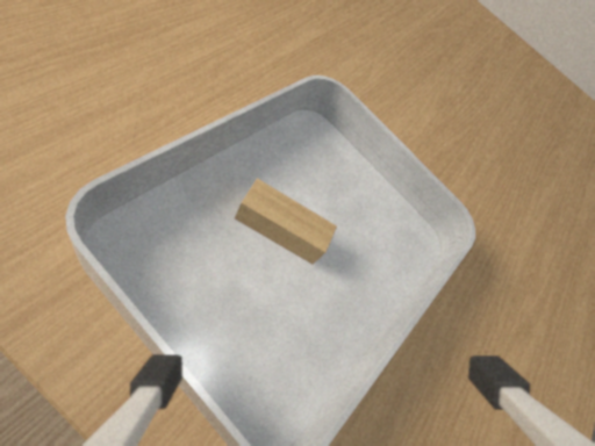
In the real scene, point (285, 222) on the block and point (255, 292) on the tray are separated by 55 millimetres, point to point.
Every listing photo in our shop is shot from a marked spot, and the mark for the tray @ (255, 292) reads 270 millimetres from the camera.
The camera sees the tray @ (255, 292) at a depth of 270 millimetres.
